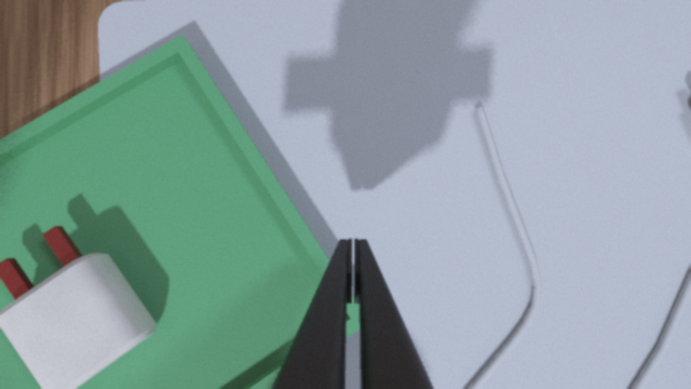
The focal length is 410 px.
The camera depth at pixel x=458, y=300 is 18.6 cm.
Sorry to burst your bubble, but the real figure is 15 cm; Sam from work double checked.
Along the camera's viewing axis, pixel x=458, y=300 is 15 cm out.
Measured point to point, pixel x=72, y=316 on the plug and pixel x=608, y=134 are 19.8 cm apart.
